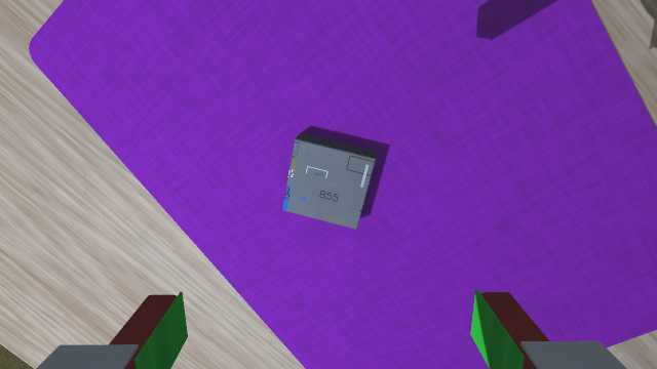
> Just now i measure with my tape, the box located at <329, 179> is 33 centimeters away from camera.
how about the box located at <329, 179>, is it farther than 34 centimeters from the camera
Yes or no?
no
